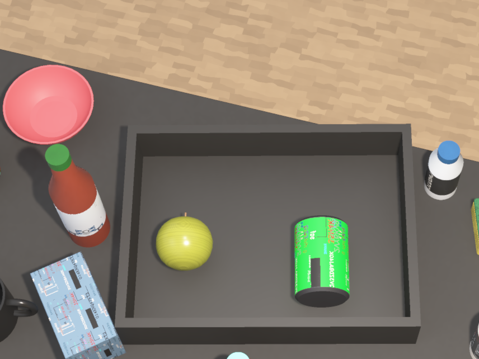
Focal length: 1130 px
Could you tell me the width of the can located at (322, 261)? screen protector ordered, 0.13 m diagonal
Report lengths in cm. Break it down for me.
Distance from the camera ≈ 152.8 cm
Edges: (295, 261), (348, 261)
Size in the image = 348 - 295 = 53 px
Real size = distance from the camera * size in the image / focal length = 152.8 * 53 / 1130 = 7.2 cm
